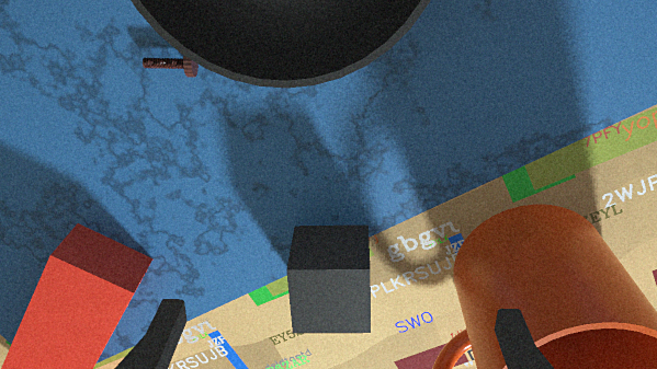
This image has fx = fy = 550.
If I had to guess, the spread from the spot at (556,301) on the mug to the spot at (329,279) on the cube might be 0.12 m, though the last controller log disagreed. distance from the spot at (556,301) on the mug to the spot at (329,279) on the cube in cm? roughly 10.2cm
